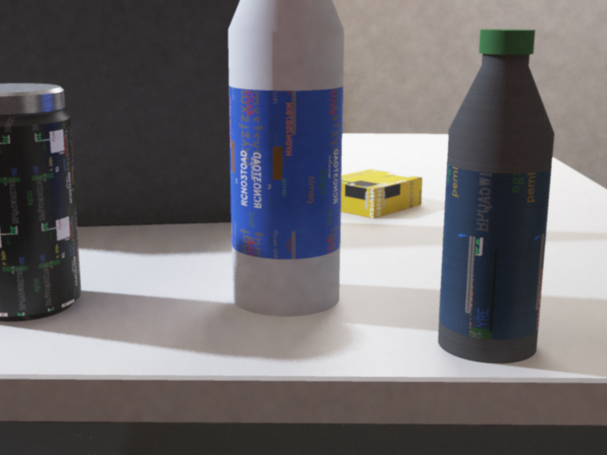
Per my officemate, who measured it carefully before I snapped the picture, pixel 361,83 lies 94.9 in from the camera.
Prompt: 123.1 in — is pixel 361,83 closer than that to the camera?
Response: yes

